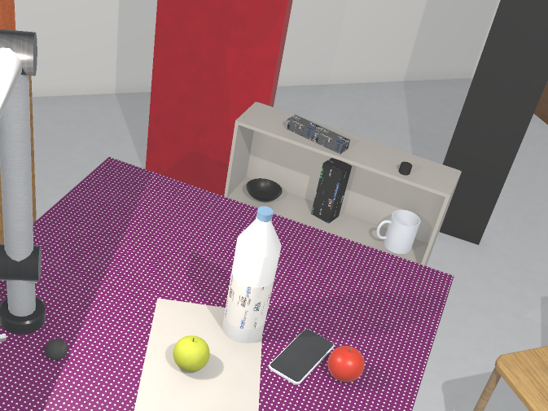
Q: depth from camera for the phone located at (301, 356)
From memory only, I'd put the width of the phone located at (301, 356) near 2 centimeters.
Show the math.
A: Physical size ≈ 7.6 cm
Edges: (289, 344), (314, 368)
Size in the image = √((314 − 289)² + (368 − 344)²) = 35 px
Focal length ≈ 790 px
Depth = focal length × physical size / size in the image = 790 × 7.6 / 35 = 171.5 cm
